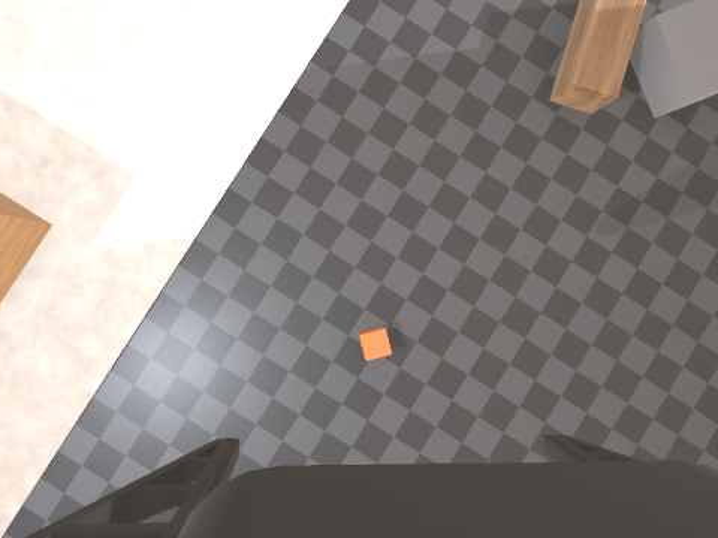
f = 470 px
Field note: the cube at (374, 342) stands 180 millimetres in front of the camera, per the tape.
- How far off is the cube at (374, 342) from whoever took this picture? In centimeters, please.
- 18 centimetres
